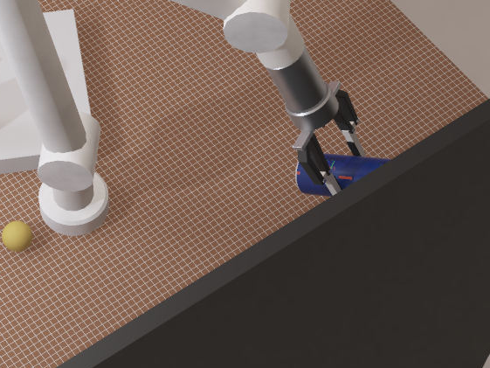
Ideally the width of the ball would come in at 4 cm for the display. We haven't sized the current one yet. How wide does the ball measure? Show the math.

Depth ≈ 172.5 cm
Edge pixels: (2, 236), (31, 236)
Span in pixels = 31 - 2 = 29 px
Focal length ≈ 1340 px
Physical span = depth · span in pixels / focal length = 172.5 · 29 / 1340 = 3.7 cm
